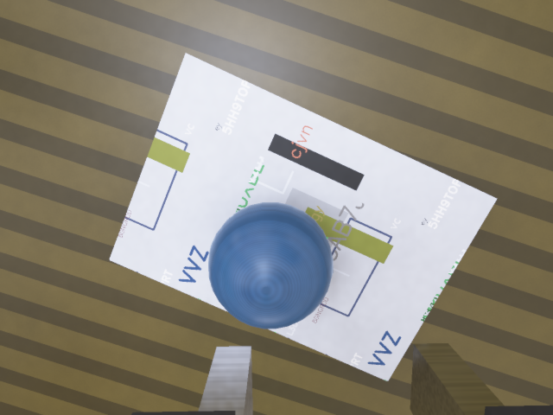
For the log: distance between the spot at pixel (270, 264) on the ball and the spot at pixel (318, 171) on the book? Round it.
Just about 8 cm.

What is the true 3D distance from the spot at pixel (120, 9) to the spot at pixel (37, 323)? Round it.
About 23 cm, straight-line.

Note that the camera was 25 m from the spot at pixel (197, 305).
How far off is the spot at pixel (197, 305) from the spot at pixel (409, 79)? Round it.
Looks like 21 cm.

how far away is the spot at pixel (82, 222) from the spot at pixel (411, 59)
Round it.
It comes to 24 cm.

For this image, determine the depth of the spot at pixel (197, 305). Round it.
About 25 cm, going by the photo. Is 25 m a typo?

